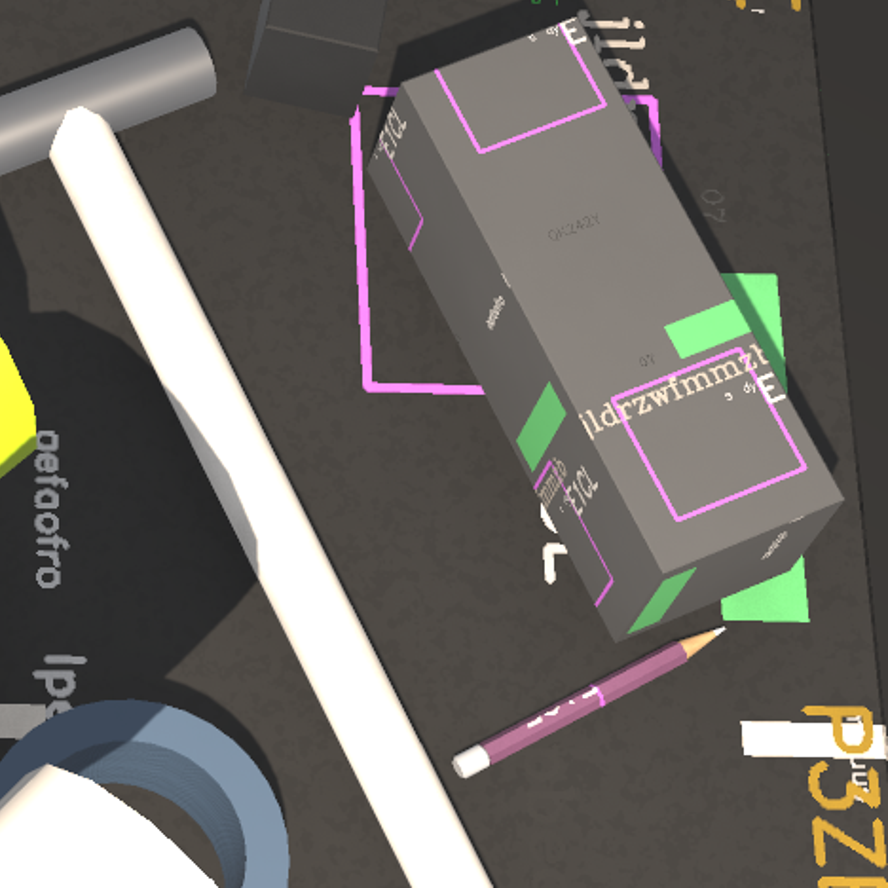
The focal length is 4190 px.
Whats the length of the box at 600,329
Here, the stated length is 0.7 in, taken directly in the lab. About 0.7 feet, going by the photo. Is 0.7 in a typo?
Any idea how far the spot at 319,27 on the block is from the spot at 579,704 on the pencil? Roughly 0.8 feet.
